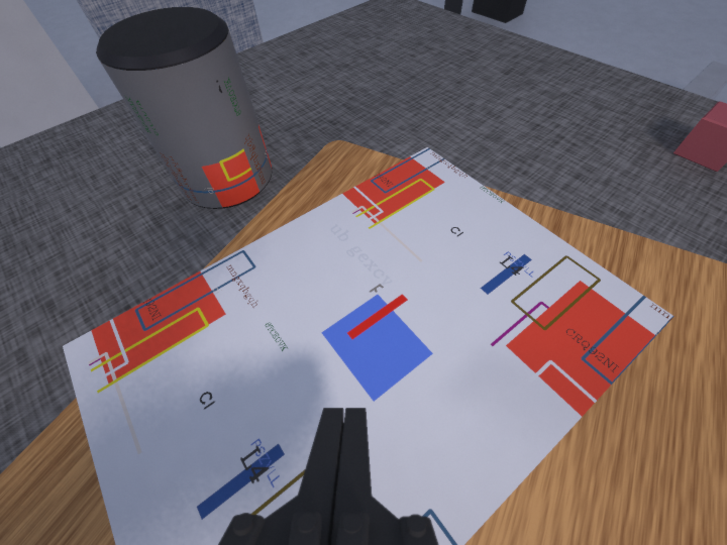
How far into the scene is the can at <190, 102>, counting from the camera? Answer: roughly 20 cm
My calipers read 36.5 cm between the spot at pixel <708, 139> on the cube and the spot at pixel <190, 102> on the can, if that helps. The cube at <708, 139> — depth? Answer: roughly 26.3 cm
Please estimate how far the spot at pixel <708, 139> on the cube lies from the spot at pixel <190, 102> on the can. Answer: 36.5 cm
